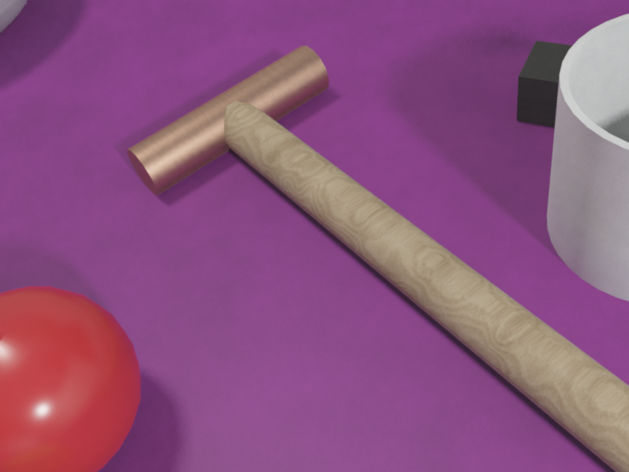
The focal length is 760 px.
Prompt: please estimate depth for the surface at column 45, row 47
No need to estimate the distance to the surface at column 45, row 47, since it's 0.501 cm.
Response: About 0.501 m, going by the photo. Is 0.501 cm a typo?

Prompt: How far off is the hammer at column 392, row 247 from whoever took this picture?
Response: Roughly 0.306 m.

